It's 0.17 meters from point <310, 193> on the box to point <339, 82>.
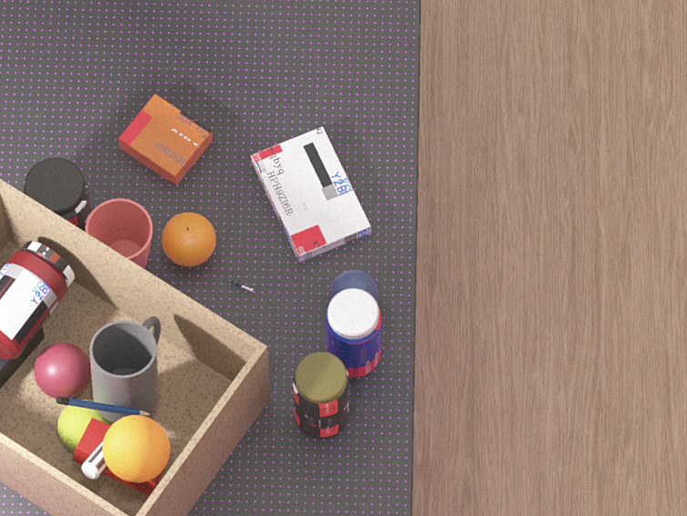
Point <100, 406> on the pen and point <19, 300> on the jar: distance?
0.17 meters.
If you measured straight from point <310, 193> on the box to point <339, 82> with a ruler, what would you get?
0.17 meters.
